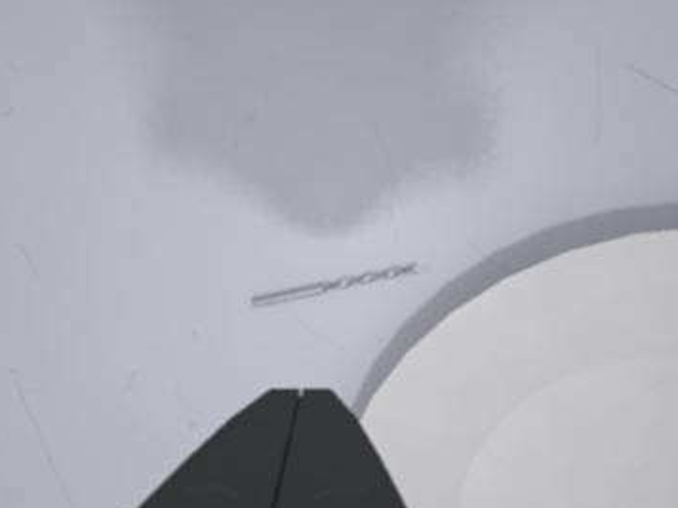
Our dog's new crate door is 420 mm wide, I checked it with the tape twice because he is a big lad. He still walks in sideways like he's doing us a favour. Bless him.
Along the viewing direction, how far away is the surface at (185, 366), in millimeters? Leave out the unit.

185

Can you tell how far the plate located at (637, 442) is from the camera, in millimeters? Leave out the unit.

169

